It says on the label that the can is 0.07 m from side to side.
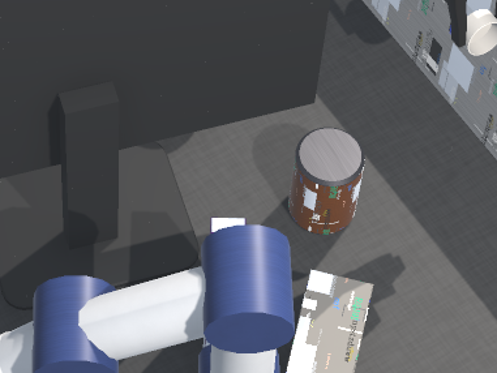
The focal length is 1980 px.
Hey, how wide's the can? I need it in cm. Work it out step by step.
Actual size = 7.0 cm (from the question)
No estimate is needed, so the answer is 7.0 cm.
